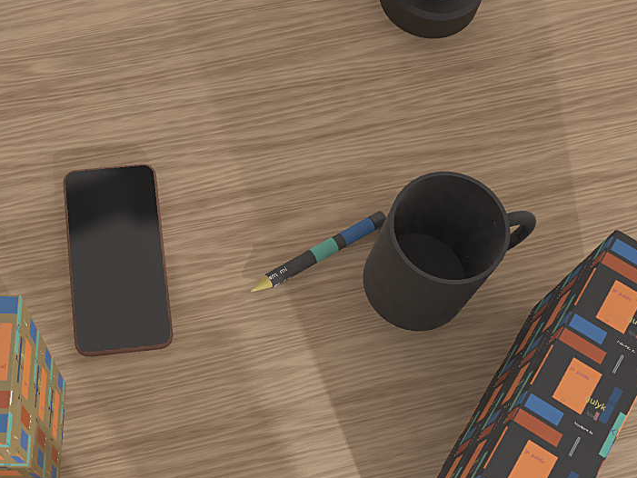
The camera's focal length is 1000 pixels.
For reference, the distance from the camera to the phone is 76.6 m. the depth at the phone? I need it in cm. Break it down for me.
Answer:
76.6 m can't be right, so I'll go by the picture.
Actual span: about 15.1 cm
Opposite edges: (106, 167), (125, 353)
Span in pixels = sqrt((125 - 106)^2 + (353 - 167)^2) = 187 px
Depth = focal length * actual span / span in pixels = 1000 * 15.1 / 187 = 80.7 cm
